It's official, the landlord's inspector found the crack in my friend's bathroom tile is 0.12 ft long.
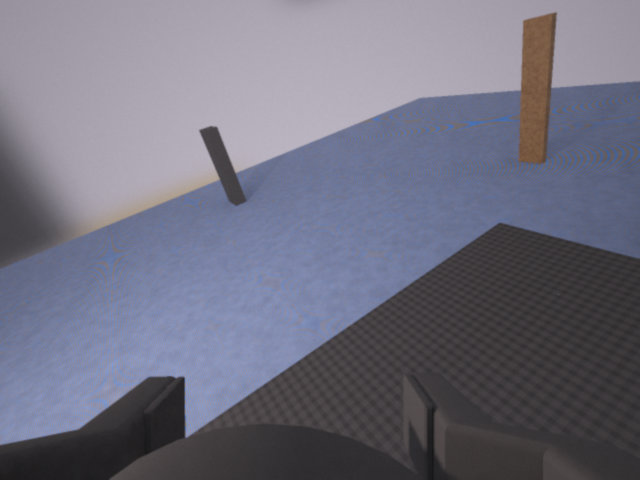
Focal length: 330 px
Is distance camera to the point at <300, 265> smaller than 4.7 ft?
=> No.
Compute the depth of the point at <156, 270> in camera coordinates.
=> ~8.1 ft.
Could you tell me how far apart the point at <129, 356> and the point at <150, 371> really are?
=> ~0.7 ft.
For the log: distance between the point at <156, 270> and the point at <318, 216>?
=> ~4.2 ft.
